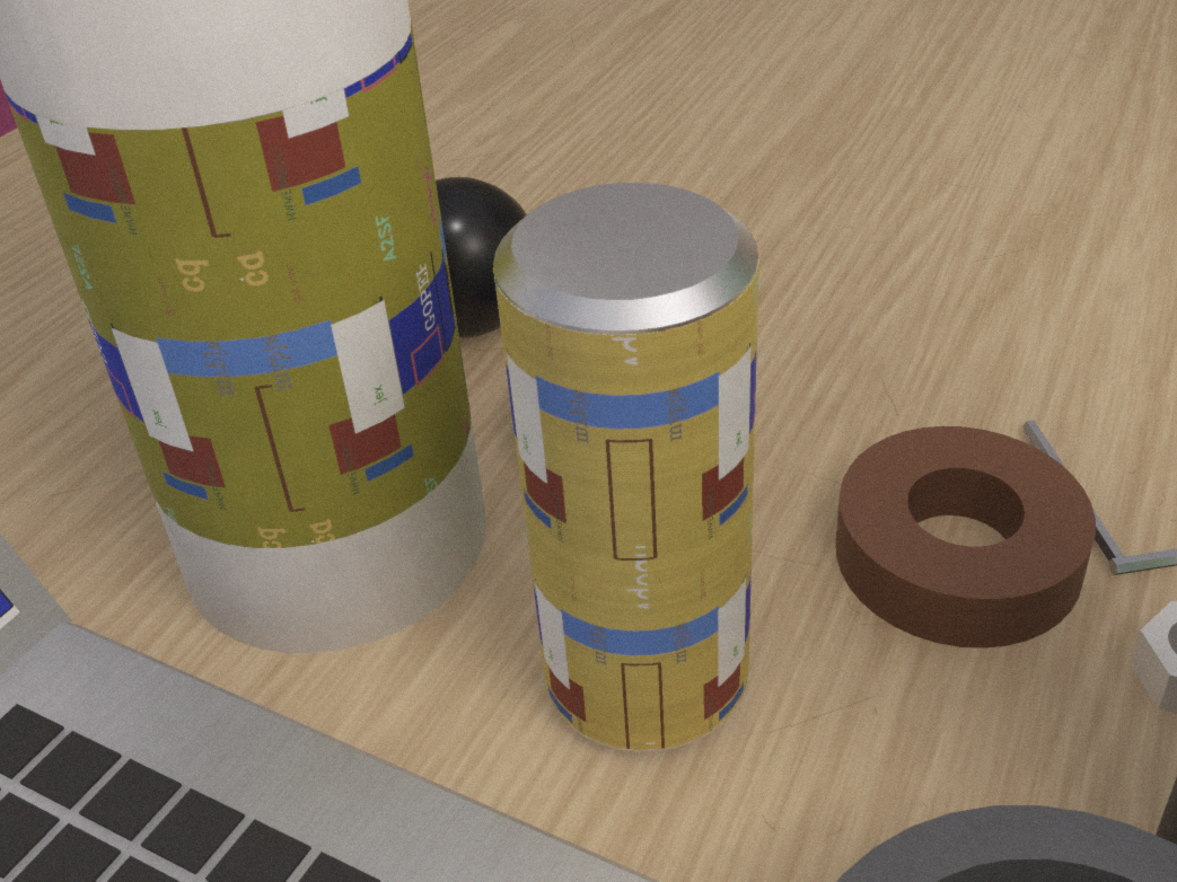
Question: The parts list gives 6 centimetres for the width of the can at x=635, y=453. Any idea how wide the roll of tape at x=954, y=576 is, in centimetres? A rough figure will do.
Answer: About 8 centimetres

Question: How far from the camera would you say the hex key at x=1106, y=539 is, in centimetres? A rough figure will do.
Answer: About 43 centimetres

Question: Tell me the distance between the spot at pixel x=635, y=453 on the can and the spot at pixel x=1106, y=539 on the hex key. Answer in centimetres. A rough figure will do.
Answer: About 21 centimetres

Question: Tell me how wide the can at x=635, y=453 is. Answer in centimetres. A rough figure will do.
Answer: 6 centimetres

